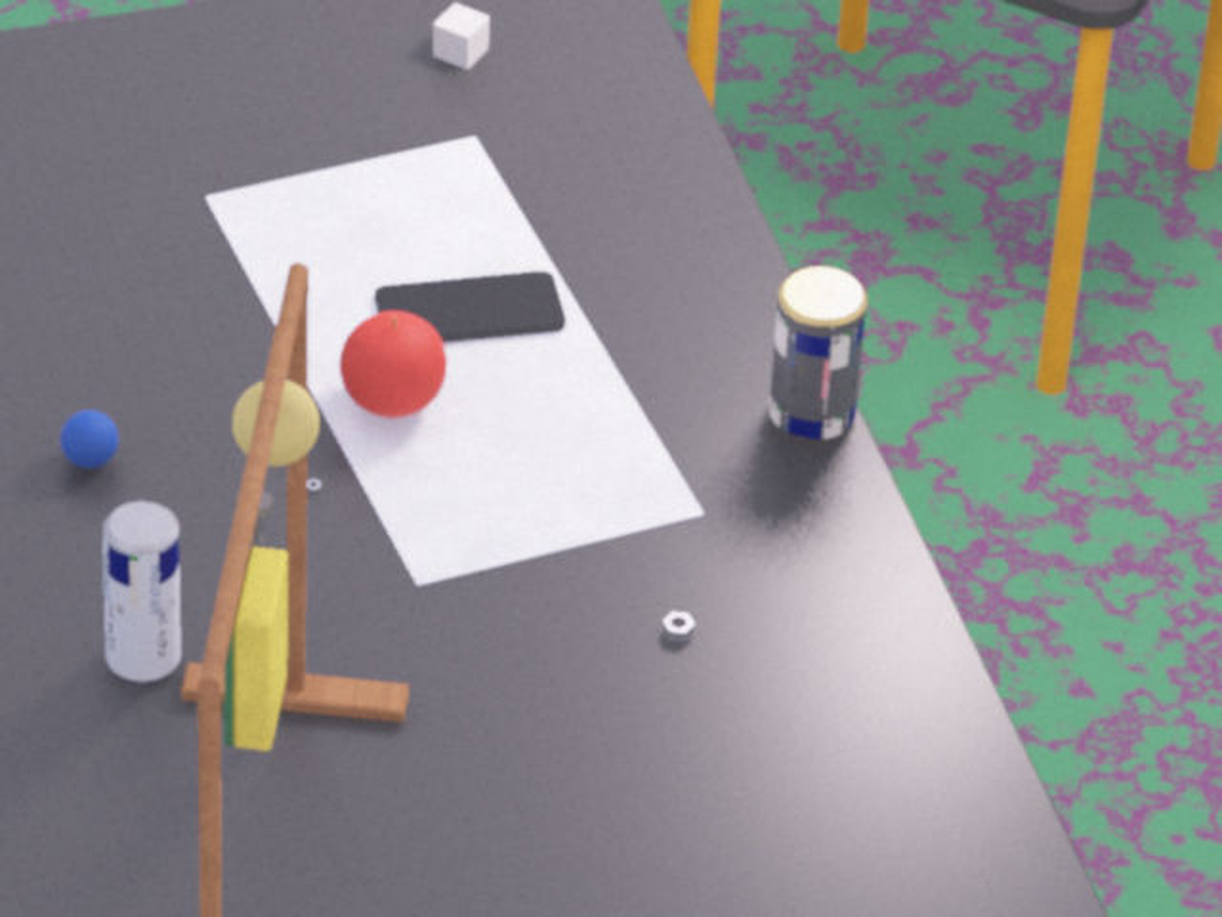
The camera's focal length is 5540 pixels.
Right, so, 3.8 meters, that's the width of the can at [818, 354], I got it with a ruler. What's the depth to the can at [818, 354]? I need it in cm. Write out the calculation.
3.8 meters can't be right, so I'll go by the picture.
True size ≈ 6.4 cm
Edges: (773, 350), (859, 357)
Size in the image = sqrt((859 - 773)^2 + (357 - 350)^2) = 86 px
Depth = focal length * true size / size in the image = 5540 * 6.4 / 86 = 412.3 cm
